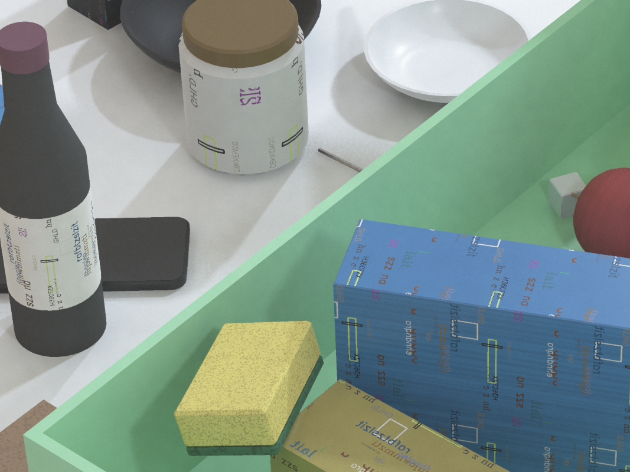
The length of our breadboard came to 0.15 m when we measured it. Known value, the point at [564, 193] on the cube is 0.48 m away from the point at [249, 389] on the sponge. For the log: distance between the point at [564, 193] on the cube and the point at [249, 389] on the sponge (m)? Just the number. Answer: 0.48
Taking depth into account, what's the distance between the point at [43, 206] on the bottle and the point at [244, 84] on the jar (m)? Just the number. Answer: 0.28
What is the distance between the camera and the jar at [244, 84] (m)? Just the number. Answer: 2.25
